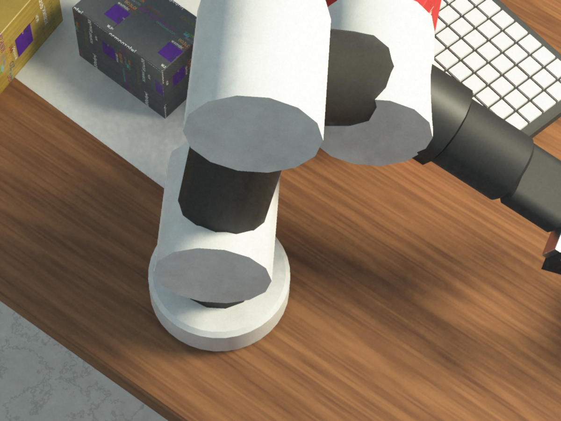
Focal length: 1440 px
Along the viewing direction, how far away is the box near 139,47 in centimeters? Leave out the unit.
131.9
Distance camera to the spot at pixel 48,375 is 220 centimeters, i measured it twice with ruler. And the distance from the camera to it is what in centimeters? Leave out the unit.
220
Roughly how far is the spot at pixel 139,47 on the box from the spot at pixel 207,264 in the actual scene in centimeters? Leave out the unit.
27.3
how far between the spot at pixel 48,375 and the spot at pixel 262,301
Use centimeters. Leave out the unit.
104.7
